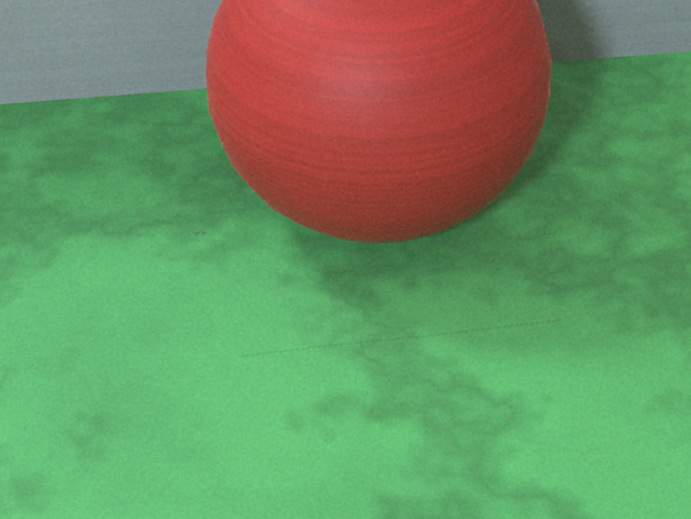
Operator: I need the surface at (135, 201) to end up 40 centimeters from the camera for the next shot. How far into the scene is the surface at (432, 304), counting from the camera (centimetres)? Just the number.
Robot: 41.4
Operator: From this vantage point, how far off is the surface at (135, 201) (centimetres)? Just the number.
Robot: 44.4
